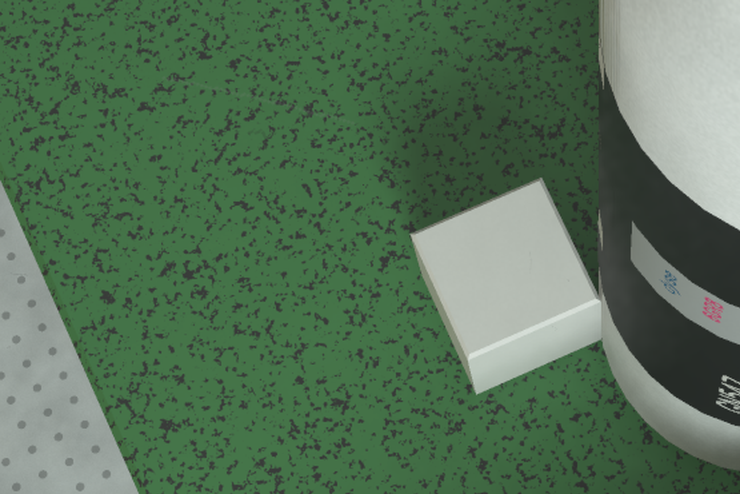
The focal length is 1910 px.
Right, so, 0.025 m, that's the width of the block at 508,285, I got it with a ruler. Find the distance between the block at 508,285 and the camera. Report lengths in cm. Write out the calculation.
Real size = 2.5 cm (given)
Endpoints: (441, 315), (577, 254)
Size in pixels = sqrt((577 - 441)^2 + (315 - 254)^2) = 149 px
Distance = focal length * real size / size in pixels = 1910 * 2.5 / 149 = 32.0 cm
